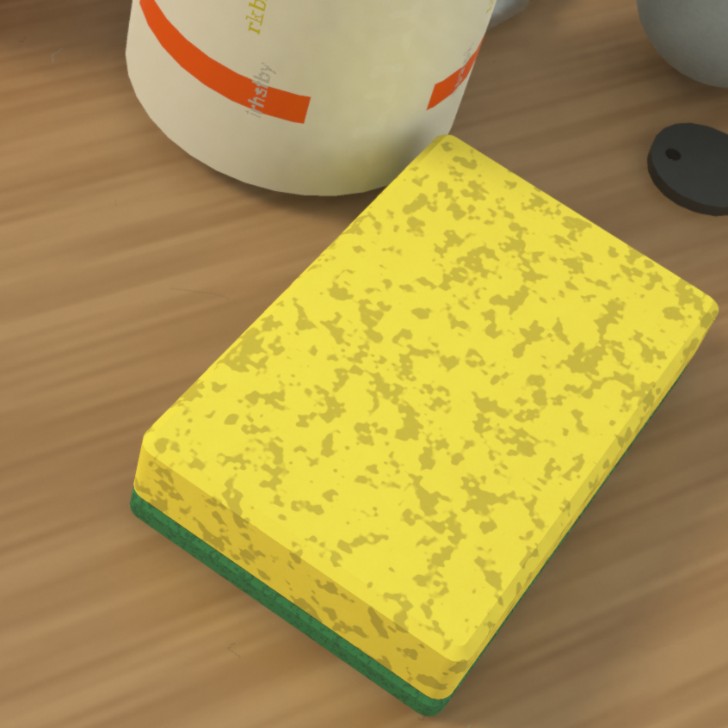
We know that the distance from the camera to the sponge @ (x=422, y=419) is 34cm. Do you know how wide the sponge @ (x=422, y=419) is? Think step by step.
Distance from the camera = 34.0 cm (from the question)
Edge pixels: (275, 301), (579, 518)
Size in pixels = sqrt((579 - 275)^2 + (518 - 301)^2) = 374 px
Focal length: about 1790 px
Actual size = distance from the camera * size in pixels / focal length = 34.0 * 374 / 1790 = 7.1 cm
